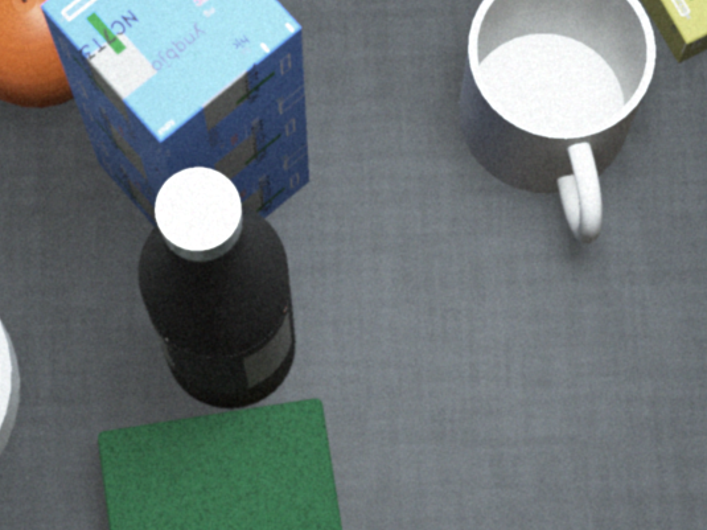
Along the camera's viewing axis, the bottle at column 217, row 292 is 83 centimetres out.
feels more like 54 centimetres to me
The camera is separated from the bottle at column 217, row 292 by 83 centimetres.
